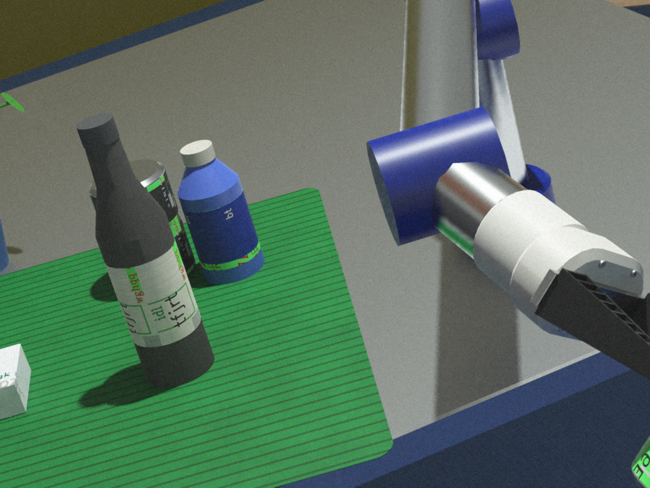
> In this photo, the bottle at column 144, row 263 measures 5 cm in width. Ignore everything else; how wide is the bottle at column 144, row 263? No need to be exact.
5 cm
